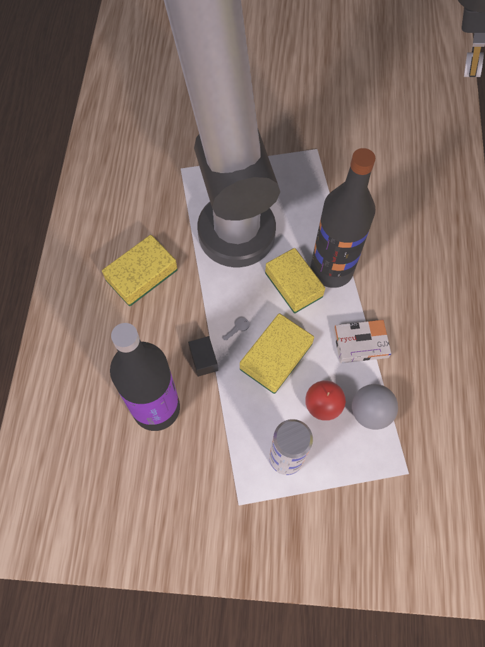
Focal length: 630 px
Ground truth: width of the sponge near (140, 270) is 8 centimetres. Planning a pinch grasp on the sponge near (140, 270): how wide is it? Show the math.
Real size = 8.0 cm (given)
No estimate is needed, so the answer is 8.0 cm.
